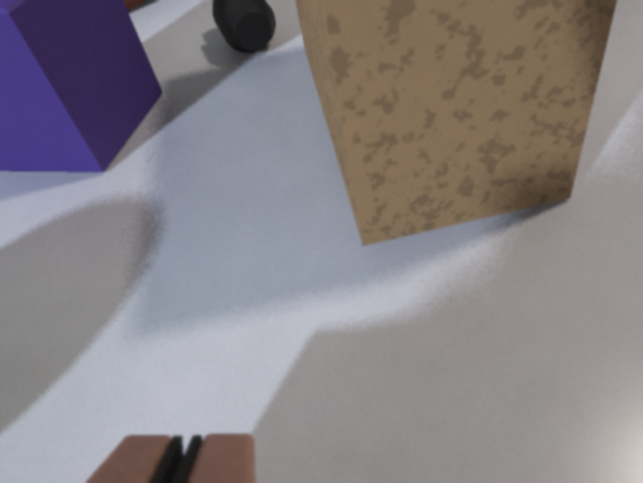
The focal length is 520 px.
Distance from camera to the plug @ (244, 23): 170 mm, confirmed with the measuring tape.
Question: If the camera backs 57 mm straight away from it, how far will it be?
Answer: It works out to 227 mm.

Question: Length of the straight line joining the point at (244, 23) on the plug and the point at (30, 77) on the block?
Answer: I get 70 mm.

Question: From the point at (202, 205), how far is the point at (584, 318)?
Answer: It comes to 88 mm.

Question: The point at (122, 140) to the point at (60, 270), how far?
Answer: Straight line: 48 mm.

